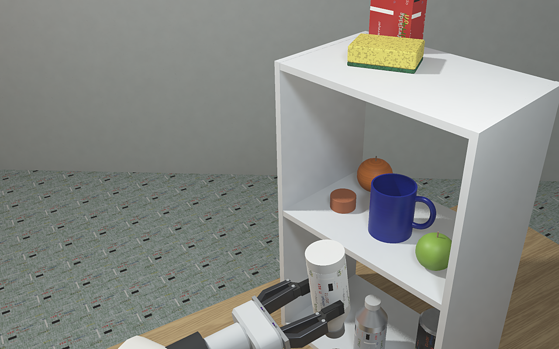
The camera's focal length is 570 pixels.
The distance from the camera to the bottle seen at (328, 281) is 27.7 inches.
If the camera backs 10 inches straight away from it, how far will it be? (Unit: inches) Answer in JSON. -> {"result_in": 37.7}
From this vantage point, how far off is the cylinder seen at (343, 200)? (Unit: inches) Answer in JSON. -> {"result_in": 39.5}
